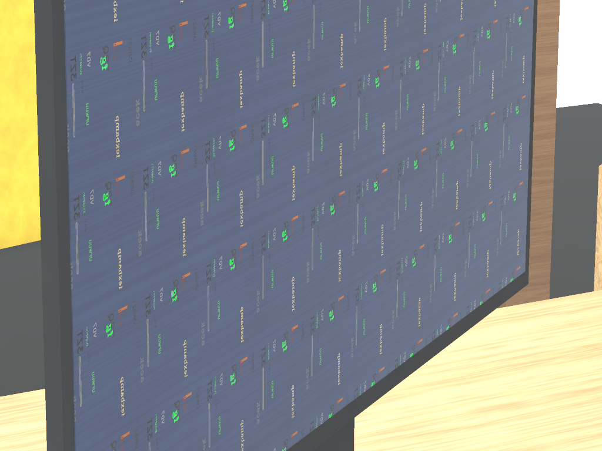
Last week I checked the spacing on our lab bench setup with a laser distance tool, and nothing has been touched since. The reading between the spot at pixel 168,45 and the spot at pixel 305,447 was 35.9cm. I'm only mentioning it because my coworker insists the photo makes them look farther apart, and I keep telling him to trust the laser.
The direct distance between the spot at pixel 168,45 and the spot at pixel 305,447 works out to 35.9cm.
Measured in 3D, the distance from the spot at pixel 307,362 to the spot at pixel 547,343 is 88.3cm.
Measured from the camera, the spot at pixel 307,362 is 141cm away.
